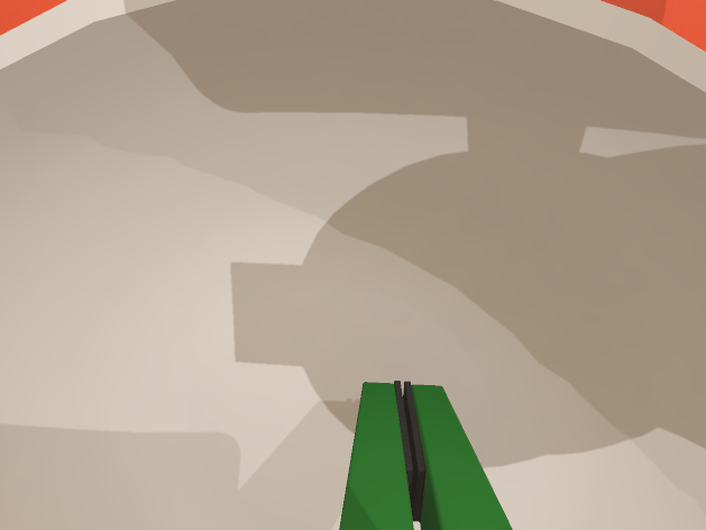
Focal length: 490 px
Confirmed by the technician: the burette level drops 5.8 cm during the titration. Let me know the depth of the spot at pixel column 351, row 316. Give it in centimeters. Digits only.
10.4
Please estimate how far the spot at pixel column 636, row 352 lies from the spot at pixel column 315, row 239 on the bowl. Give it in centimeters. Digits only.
6.3
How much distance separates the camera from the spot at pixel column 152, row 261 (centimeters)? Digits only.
9.6
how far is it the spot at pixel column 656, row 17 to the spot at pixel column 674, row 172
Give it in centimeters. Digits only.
4
